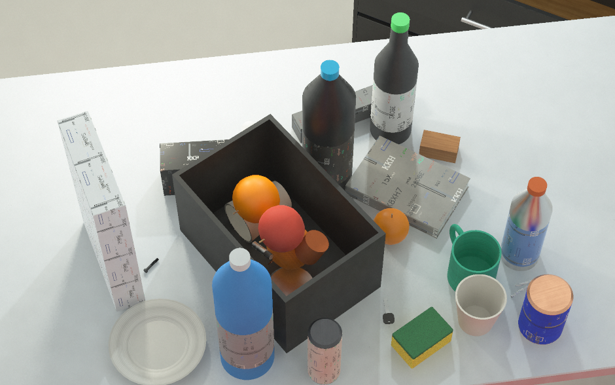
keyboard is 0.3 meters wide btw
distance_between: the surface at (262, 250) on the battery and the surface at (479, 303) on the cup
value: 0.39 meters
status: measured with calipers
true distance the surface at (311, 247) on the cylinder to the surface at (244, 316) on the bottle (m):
0.21
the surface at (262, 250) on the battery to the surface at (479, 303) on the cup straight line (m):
0.39
